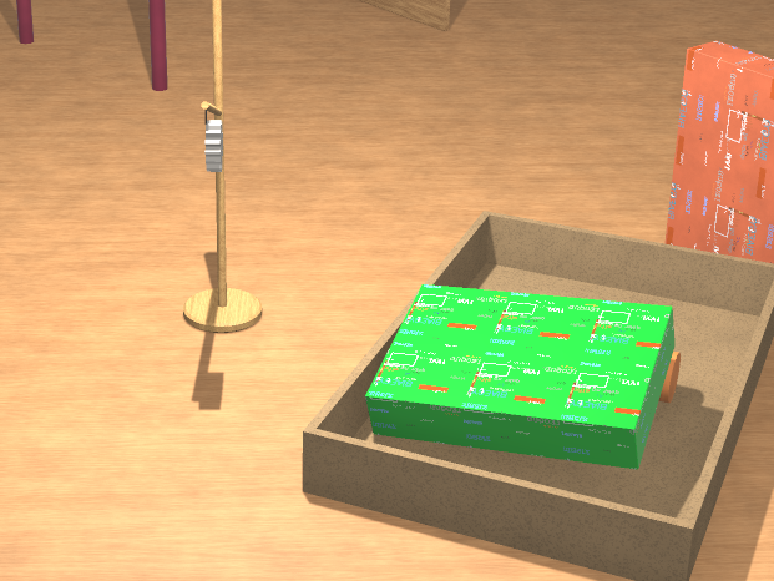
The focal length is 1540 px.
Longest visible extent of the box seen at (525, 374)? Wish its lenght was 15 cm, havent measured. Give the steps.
Distance ≈ 168.6 cm
Edge pixels: (387, 352), (660, 388)
Size in pixels = √((660 - 387)² + (388 - 352)²) = 275 px
Actual size = distance · size in pixels / focal length = 168.6 · 275 / 1540 = 30.1 cm
